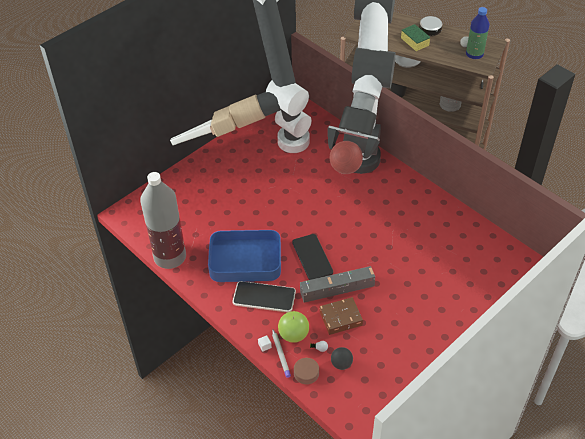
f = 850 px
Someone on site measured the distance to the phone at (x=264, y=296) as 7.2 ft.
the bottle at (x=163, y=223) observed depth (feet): 7
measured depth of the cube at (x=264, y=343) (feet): 6.8
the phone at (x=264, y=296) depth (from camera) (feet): 7.2
